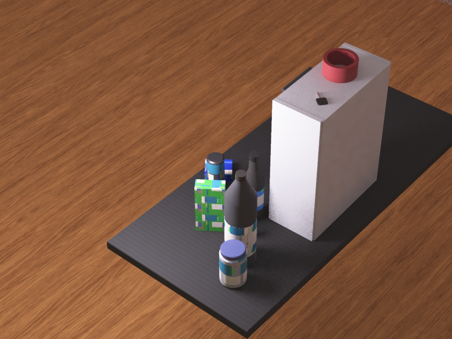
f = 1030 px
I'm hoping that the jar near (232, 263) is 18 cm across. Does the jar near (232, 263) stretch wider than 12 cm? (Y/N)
N

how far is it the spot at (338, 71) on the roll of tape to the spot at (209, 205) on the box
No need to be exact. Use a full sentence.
In the real scene, the spot at (338, 71) on the roll of tape and the spot at (209, 205) on the box are separated by 52 cm, point to point.

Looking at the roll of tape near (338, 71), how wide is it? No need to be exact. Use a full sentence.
The true width of the roll of tape near (338, 71) is 9 cm.

